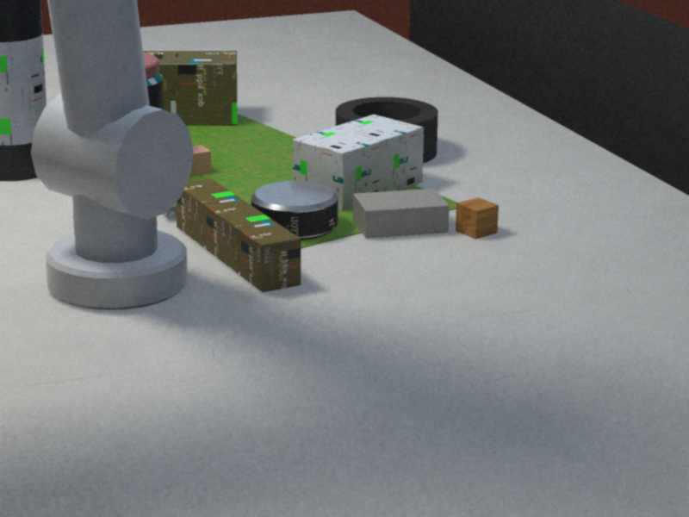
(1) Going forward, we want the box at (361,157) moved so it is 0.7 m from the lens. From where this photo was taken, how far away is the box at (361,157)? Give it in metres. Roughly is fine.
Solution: It's roughly 1.7 m from the lens.
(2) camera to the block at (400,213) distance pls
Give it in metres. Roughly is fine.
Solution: The block at (400,213) sits about 1.7 m away.
